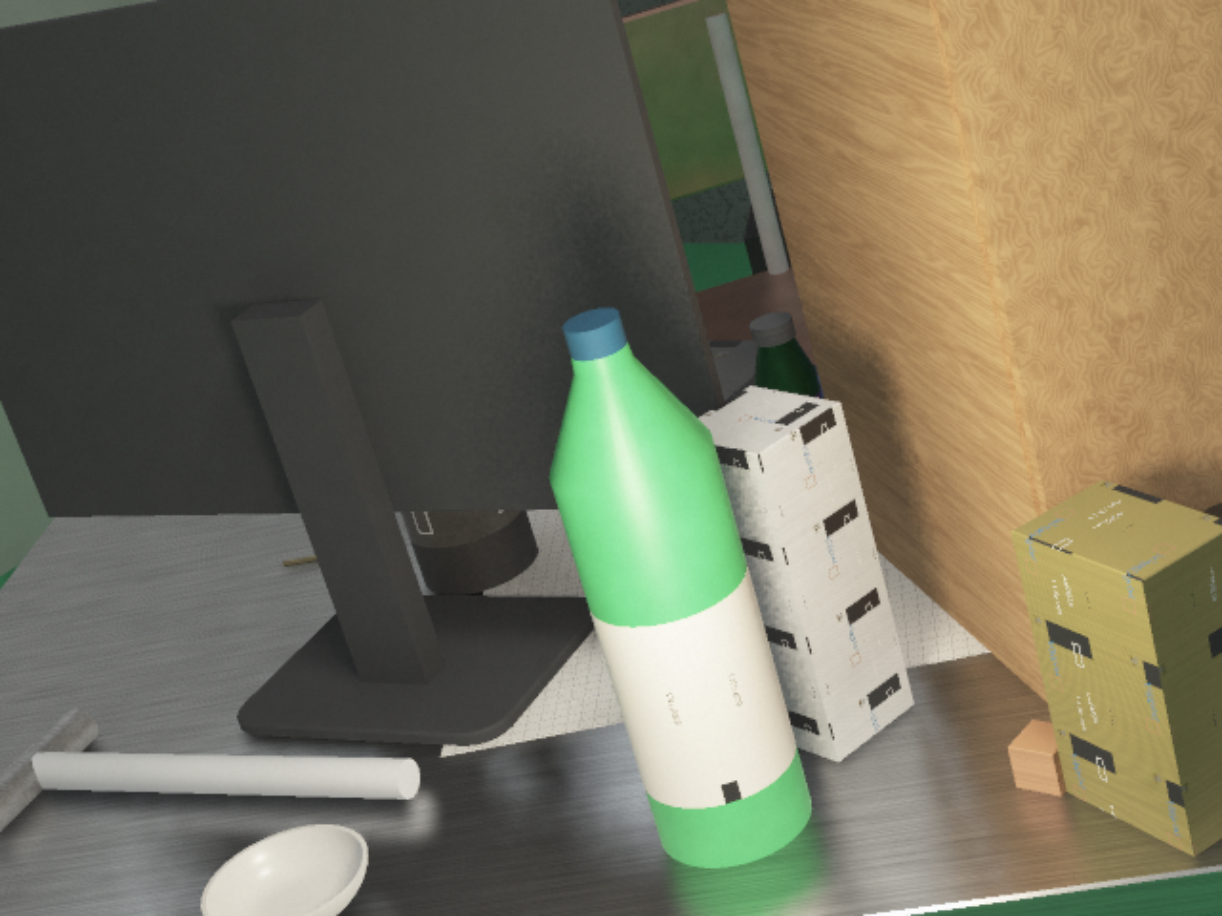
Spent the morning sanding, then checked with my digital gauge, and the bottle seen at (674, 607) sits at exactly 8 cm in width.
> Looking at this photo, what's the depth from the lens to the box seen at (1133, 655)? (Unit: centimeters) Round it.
The range from the camera to the box seen at (1133, 655) is 100 cm.
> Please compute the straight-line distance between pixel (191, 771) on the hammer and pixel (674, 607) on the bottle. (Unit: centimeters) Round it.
Measured in 3D, the distance from pixel (191, 771) on the hammer to pixel (674, 607) on the bottle is 41 cm.
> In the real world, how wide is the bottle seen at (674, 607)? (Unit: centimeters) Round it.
The bottle seen at (674, 607) has a width of 8 cm.
